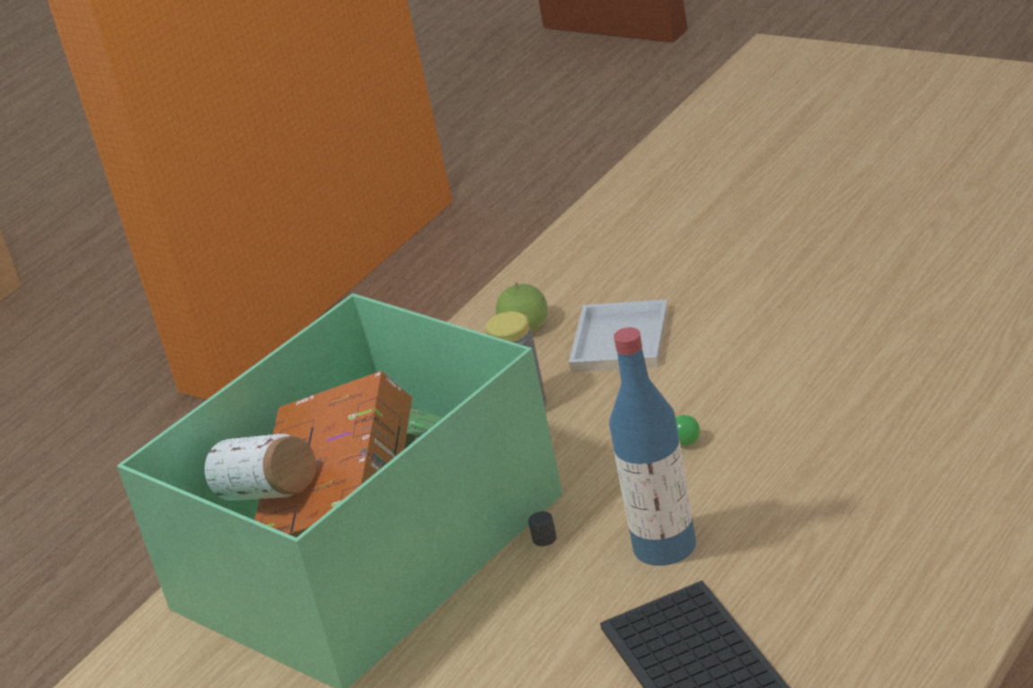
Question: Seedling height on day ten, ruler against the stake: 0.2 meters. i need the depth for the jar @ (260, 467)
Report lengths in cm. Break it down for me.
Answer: Physical size ≈ 7.0 cm
Endpoints: (258, 437), (262, 498)
Size in the image = √((262 - 258)² + (498 - 437)²) = 61 px
Focal length ≈ 1980 px
Depth = focal length × physical size / size in the image = 1980 × 7.0 / 61 = 227.2 cm
